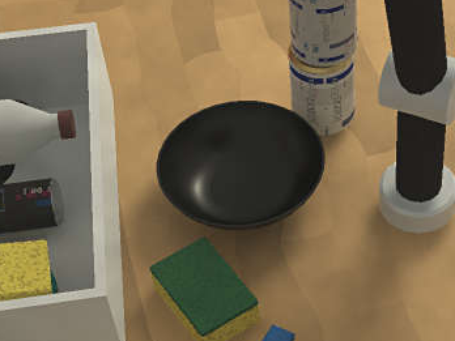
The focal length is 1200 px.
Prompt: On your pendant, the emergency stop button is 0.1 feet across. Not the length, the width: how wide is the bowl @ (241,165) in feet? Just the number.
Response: 0.6

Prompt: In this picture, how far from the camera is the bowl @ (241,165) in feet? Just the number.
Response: 4.5

